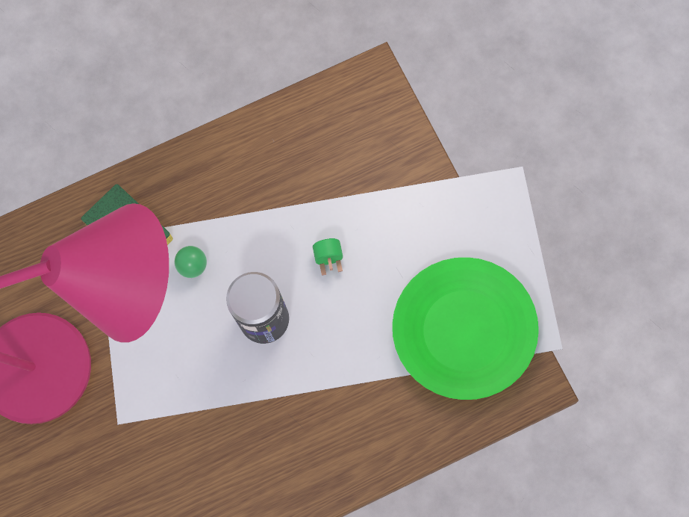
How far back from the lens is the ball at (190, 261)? Around 151 cm.
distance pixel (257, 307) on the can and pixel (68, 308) Straight line: 30 cm.
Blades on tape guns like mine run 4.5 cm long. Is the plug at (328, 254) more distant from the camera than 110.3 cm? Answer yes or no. yes
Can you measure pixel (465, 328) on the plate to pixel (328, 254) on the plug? roughly 20.3 cm
